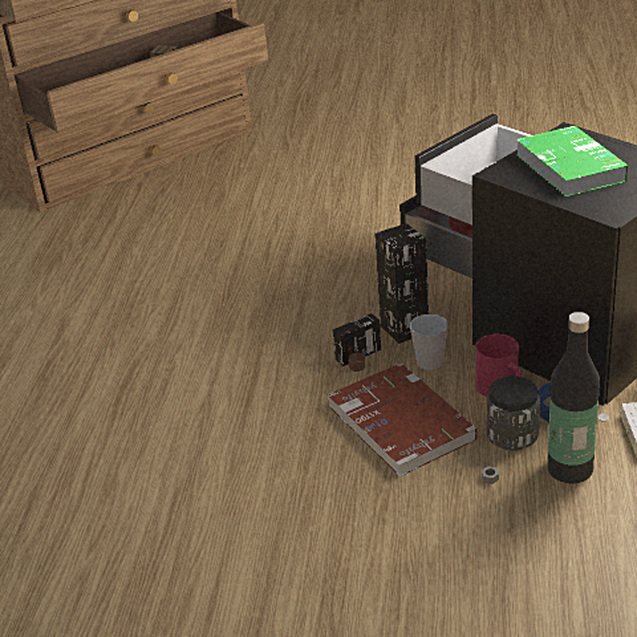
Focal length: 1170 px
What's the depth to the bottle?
1.81 metres
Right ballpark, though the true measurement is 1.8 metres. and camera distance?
1.8 metres
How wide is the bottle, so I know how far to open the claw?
0.07 metres
